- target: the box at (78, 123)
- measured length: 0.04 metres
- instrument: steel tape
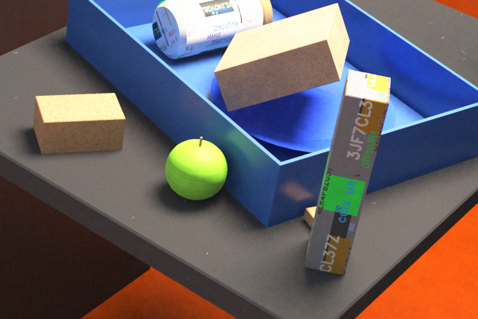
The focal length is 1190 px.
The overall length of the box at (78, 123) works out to 0.04 metres.
